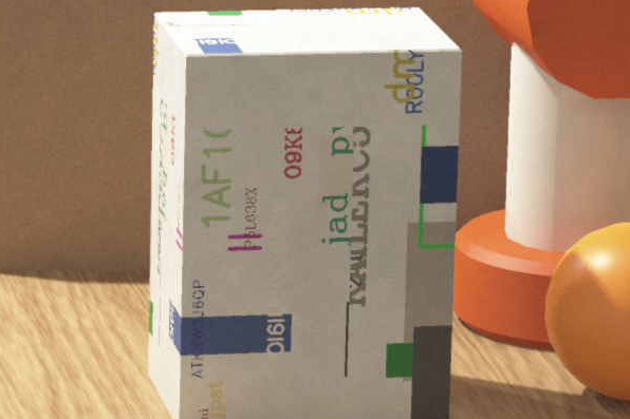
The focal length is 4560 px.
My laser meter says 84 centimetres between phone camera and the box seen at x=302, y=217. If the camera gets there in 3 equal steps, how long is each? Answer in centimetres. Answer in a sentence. That comes to 28 centimeters.
